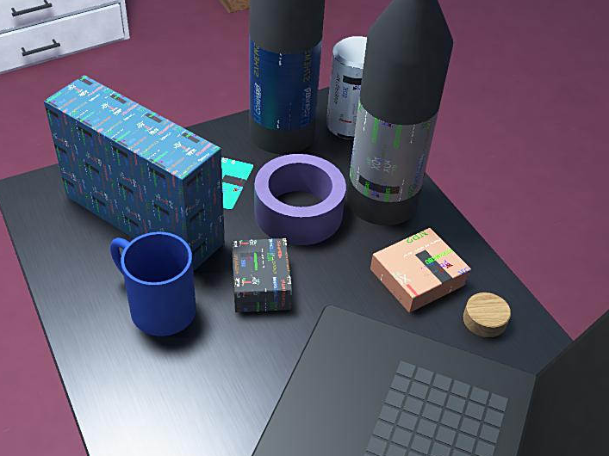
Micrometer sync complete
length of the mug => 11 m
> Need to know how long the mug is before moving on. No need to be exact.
11 m can't be right. It looks like about 11 cm.
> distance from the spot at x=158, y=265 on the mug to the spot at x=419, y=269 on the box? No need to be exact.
29 cm.
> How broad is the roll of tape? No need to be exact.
10 cm.
